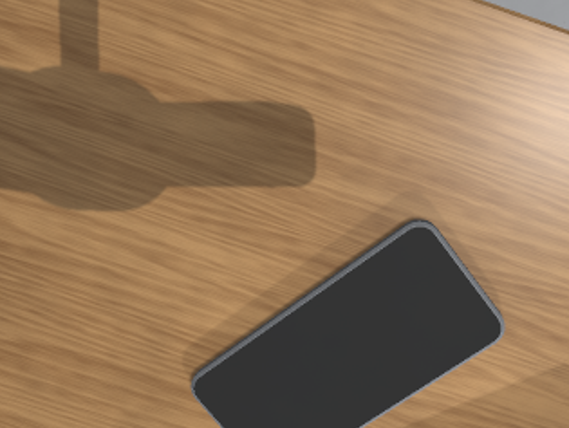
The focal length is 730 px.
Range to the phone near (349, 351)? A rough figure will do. 37 cm.
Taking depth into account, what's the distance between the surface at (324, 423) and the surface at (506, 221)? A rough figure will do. Close to 14 cm.
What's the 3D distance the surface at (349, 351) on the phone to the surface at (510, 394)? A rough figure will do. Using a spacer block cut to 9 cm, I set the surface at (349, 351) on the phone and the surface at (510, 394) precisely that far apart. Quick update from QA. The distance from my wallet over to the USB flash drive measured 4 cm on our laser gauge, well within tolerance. From what you told me, 9 cm.
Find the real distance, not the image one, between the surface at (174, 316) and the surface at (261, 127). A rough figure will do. Straight line: 11 cm.
